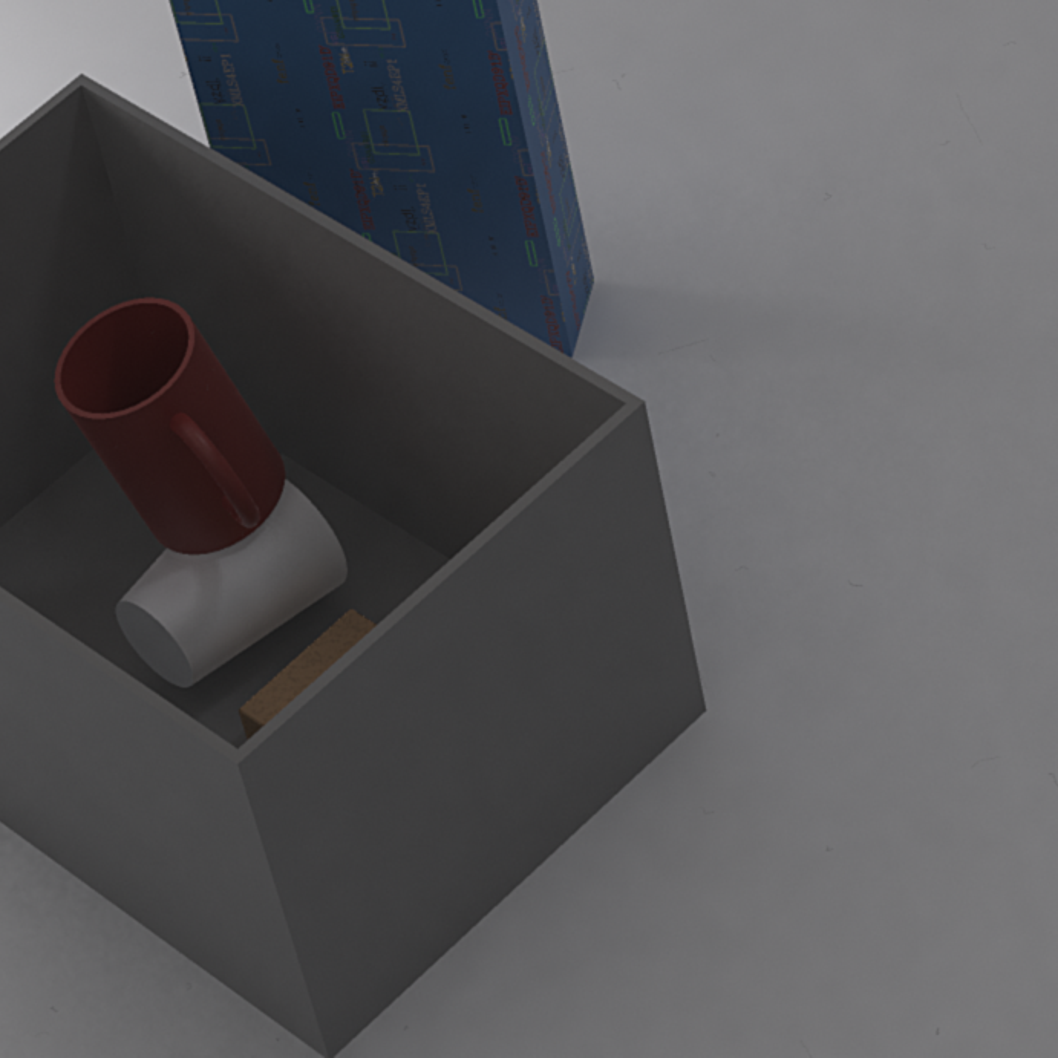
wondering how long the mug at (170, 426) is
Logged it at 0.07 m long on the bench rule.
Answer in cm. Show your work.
True span = 7.0 cm (given)
Answer: 7.0 cm
